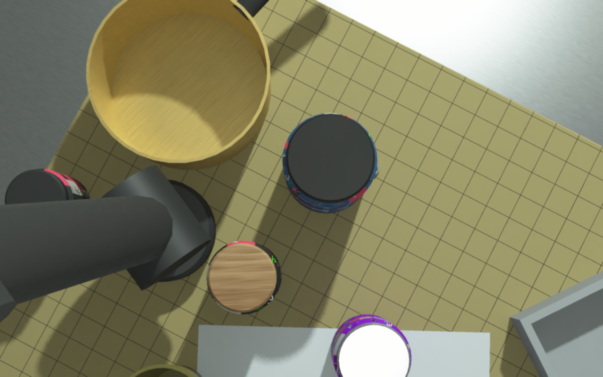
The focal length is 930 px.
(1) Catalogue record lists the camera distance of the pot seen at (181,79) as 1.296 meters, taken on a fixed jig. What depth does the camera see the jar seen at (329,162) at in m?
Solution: 1.113
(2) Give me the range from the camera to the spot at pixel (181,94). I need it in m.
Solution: 1.294
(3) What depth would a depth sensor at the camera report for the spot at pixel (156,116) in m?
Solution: 1.292
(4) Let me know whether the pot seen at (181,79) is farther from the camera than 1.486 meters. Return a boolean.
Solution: False
